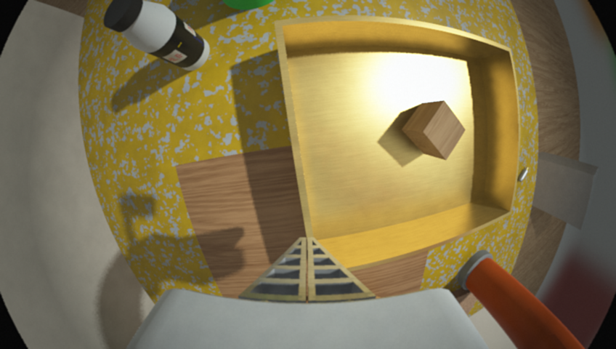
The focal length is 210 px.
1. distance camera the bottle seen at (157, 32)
Roughly 9.9 centimetres.
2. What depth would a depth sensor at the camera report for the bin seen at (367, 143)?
Roughly 22.1 centimetres.
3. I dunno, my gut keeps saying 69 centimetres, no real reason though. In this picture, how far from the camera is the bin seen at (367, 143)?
Roughly 22.1 centimetres.
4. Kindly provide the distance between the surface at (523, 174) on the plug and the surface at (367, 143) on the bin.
Roughly 36 centimetres.
